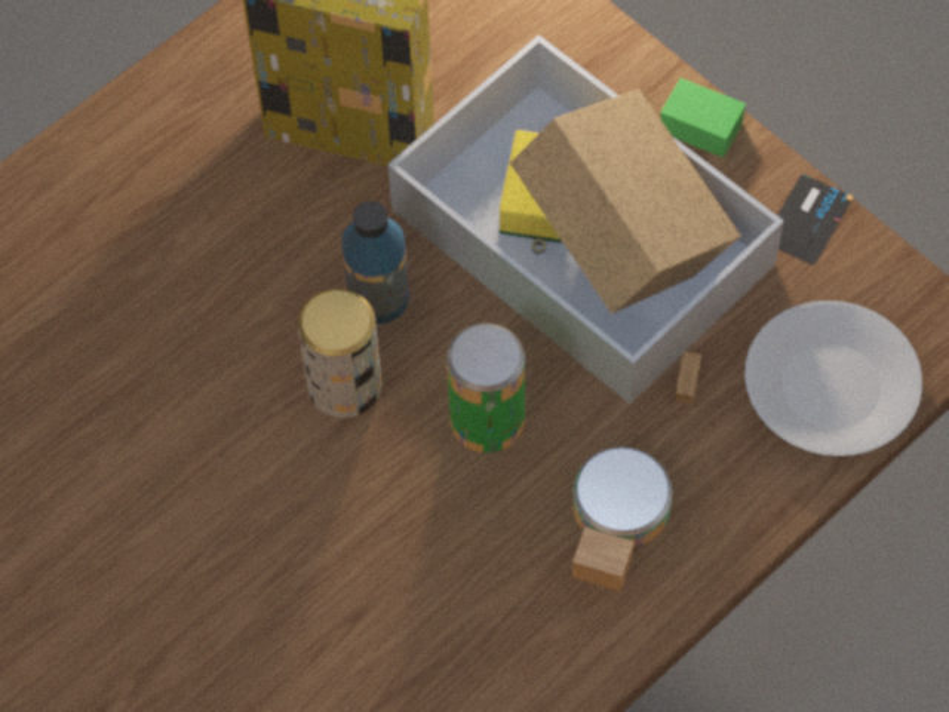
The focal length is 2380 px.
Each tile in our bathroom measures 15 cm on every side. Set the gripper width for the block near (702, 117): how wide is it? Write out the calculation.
Depth: about 223.2 cm
Endpoints: (666, 103), (737, 132)
Apparent span = sqrt((737 - 666)^2 + (132 - 103)^2) = 77 px
Real span = depth * apparent span / focal length = 223.2 * 77 / 2380 = 7.2 cm
